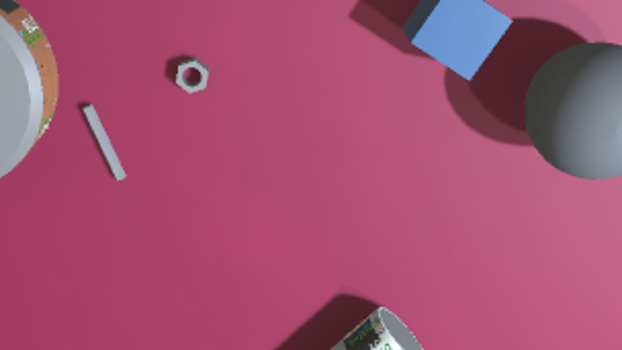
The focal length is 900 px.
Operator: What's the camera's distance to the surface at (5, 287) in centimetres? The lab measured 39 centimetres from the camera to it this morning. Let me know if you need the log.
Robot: 39 centimetres
